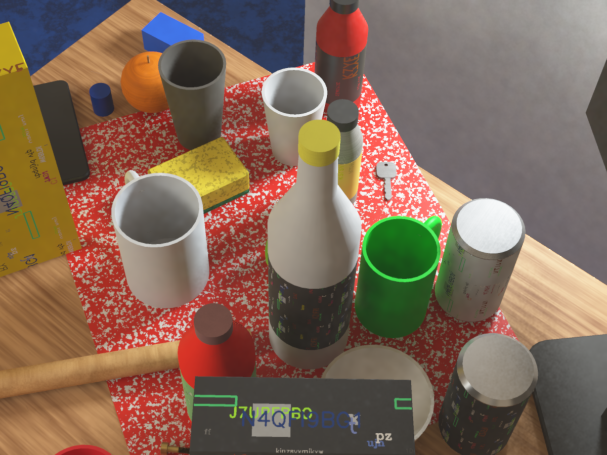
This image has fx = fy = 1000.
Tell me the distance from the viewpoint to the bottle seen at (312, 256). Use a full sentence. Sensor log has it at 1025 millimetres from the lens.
The distance between the lens and the bottle seen at (312, 256) is 1025 millimetres.
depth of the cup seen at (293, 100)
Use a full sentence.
The z-distance from the camera to the cup seen at (293, 100) is 1387 millimetres.
